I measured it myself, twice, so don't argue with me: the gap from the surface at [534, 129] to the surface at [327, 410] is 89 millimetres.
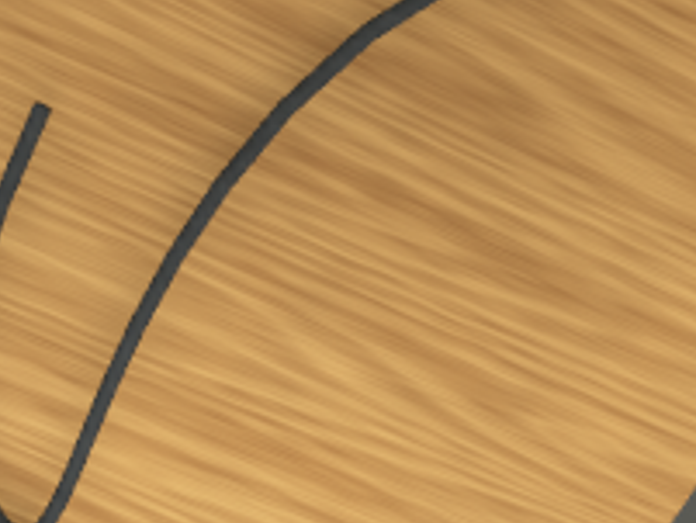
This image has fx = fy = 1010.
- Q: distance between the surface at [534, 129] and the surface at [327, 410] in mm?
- 89 millimetres
